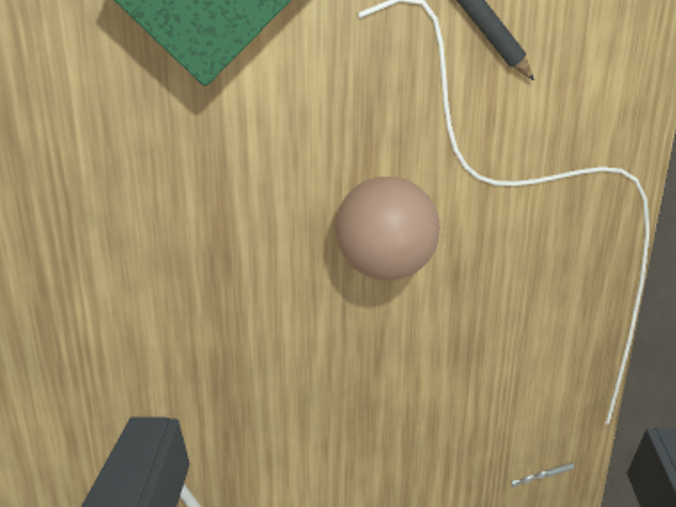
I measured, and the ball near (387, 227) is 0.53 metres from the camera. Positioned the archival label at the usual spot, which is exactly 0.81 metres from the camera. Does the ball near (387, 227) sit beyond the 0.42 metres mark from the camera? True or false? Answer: true
